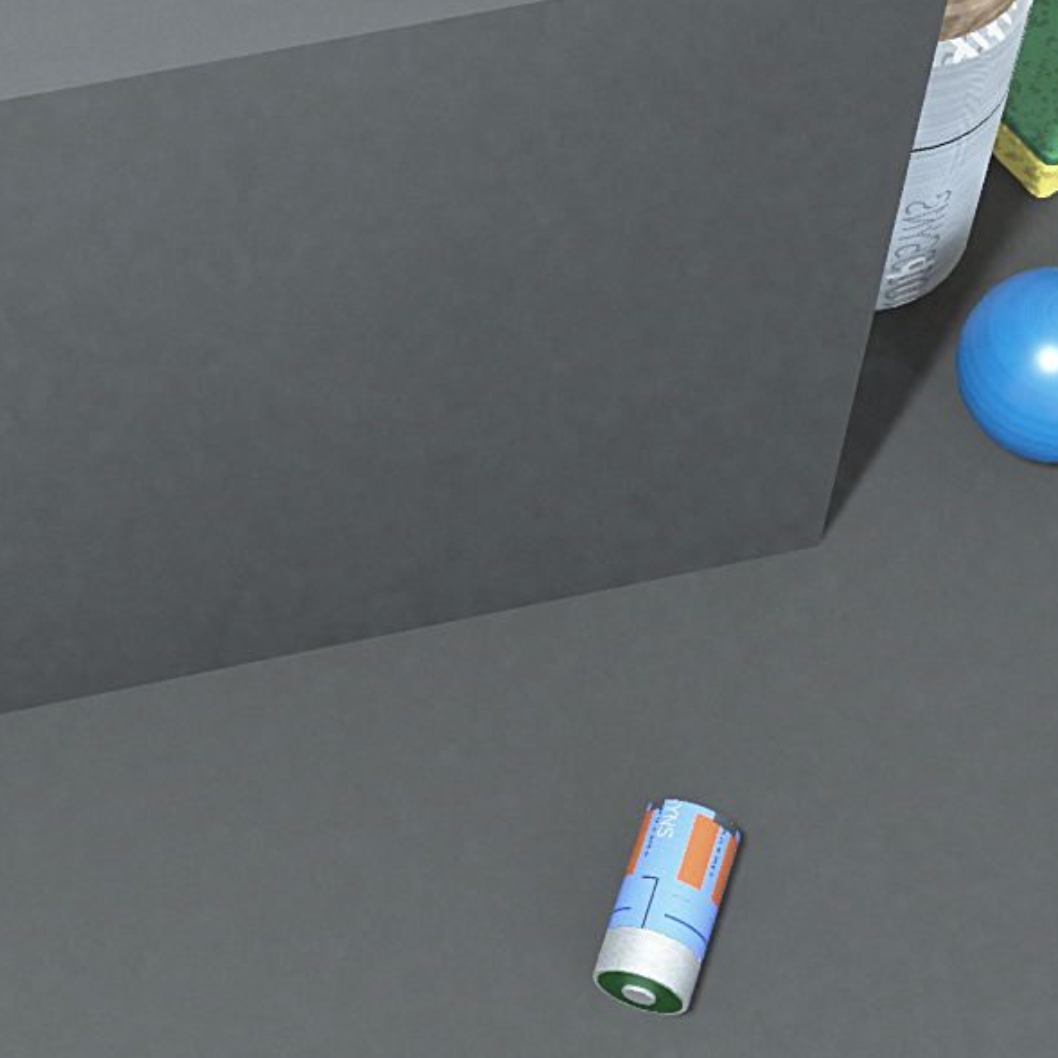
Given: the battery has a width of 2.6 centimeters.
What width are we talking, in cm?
2.6
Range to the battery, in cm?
80.5
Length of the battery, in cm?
5.6
